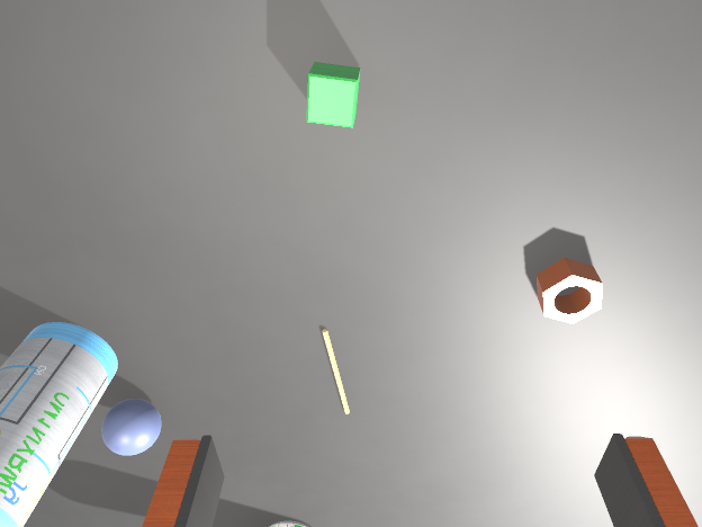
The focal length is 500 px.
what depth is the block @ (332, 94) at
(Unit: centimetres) Somewhere near 22.1 centimetres.
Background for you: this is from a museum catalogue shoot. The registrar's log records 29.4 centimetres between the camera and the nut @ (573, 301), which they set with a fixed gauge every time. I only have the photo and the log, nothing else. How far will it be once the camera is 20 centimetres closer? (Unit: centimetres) That comes to 9.4 centimetres.
